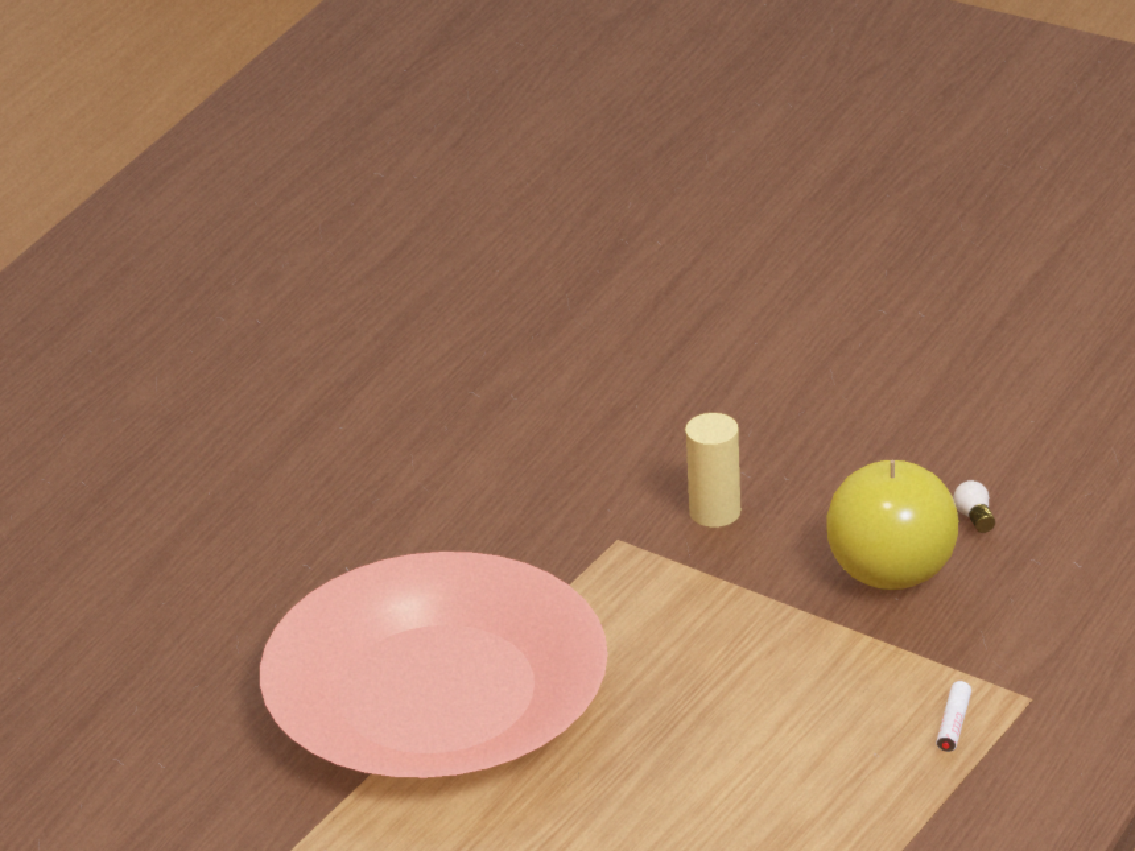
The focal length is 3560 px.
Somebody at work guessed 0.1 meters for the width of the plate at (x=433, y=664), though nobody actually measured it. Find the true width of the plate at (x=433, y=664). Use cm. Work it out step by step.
Distance from the camera ≈ 184.4 cm
Edge pixels: (260, 664), (605, 664)
Size in the image = 605 - 260 = 345 px
True size = distance from the camera * size in the image / focal length = 184.4 * 345 / 3560 = 17.9 cm
